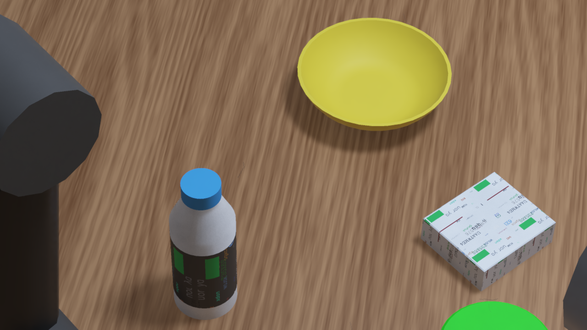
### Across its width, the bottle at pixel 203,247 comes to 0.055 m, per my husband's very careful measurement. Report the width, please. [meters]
0.055 m

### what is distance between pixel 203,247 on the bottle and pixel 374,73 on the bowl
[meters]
0.358 m

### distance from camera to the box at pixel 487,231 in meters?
1.451 m

